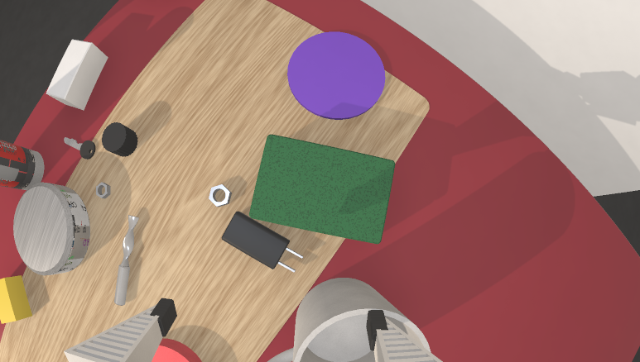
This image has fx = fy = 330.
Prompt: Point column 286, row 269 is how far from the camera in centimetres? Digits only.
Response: 26.3

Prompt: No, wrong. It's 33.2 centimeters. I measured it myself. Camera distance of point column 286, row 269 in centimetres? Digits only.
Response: 33.2

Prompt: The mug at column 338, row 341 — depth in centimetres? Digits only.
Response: 31.9

